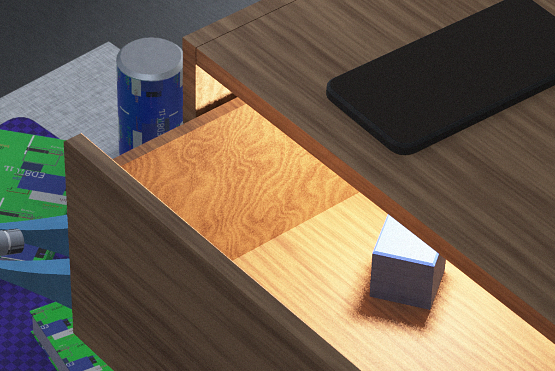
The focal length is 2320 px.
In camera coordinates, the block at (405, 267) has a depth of 1375mm.
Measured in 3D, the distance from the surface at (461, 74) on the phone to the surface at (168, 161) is 176mm.
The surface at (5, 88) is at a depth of 3387mm.
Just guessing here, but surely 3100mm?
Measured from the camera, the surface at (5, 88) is 3387mm away.
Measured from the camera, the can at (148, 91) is 2192mm away.
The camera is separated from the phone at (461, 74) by 1292mm.
